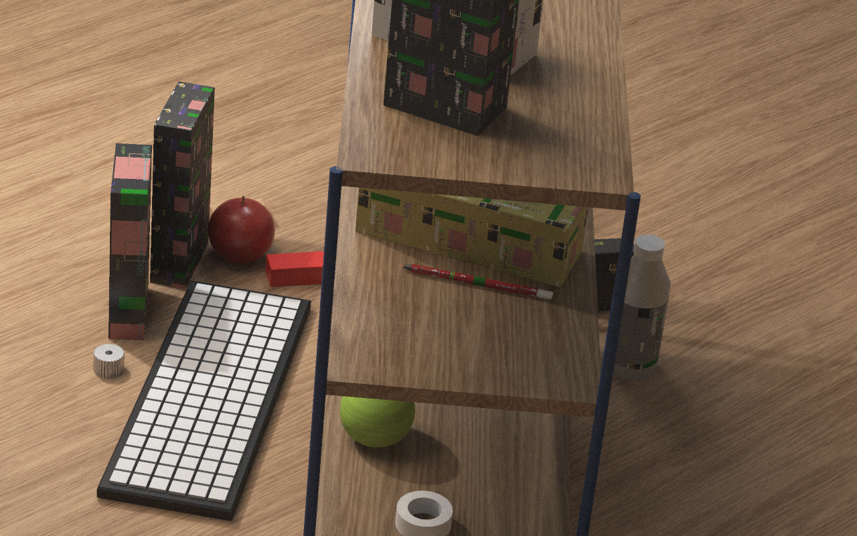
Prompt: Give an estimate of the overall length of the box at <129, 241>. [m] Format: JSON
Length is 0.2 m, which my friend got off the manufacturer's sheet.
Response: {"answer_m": 0.2}

